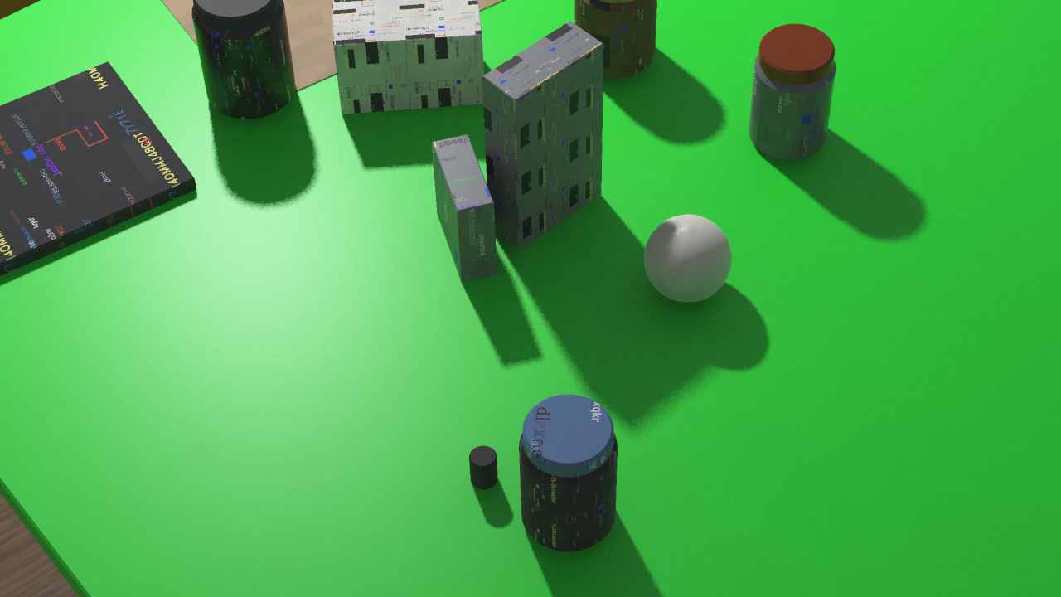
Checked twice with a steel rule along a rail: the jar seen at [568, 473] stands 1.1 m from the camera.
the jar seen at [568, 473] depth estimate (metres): 1.1
